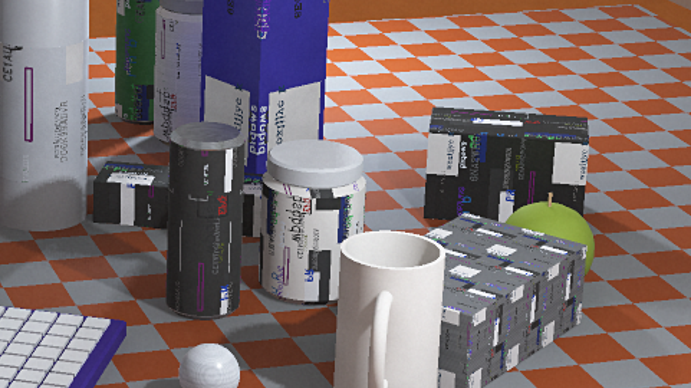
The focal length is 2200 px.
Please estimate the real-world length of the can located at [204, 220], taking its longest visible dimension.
0.14 metres.
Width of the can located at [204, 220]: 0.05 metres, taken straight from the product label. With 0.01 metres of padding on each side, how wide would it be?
0.07 metres.
